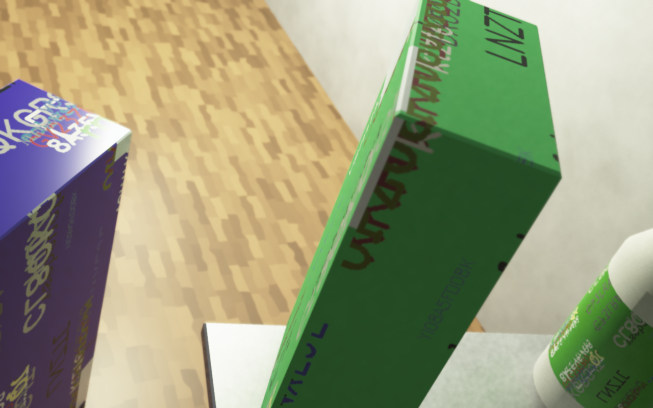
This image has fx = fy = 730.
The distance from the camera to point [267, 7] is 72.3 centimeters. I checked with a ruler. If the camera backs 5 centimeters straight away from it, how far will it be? 77.3 centimeters
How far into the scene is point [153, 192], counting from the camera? about 45.9 centimeters
